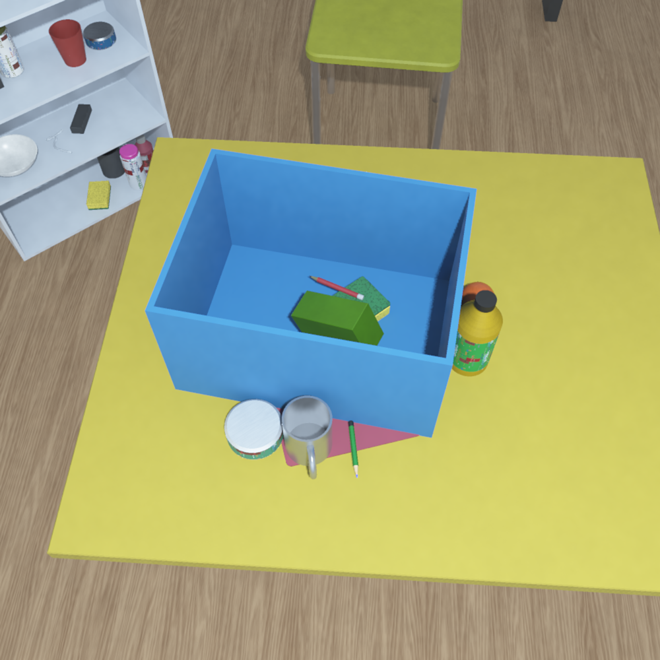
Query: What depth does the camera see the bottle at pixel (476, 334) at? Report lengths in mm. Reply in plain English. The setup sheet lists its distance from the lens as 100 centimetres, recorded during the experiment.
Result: Measured from the camera, the bottle at pixel (476, 334) is 1000 millimeters away.
